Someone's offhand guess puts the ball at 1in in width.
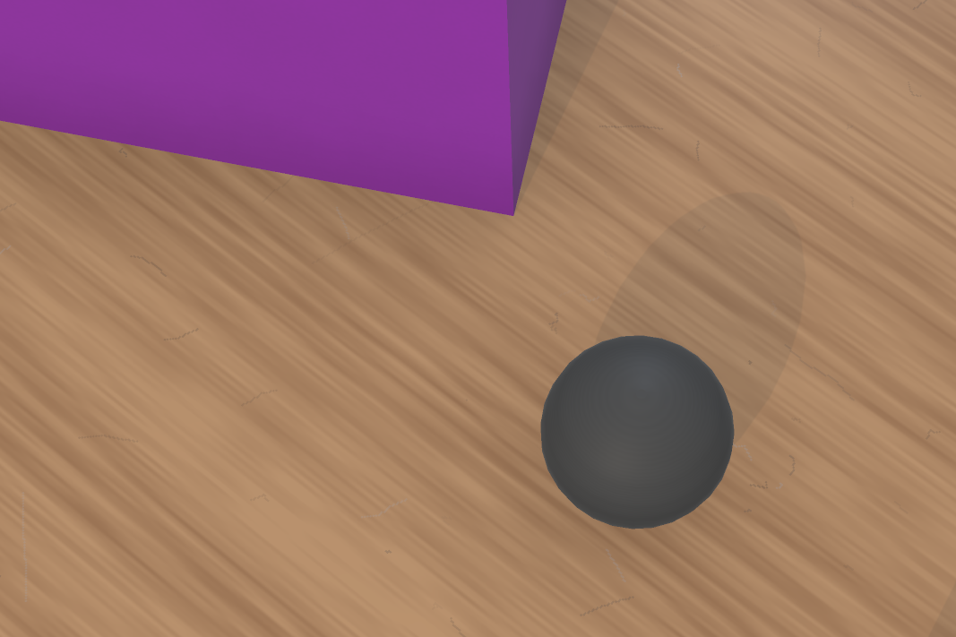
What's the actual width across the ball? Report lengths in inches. ~1.5in
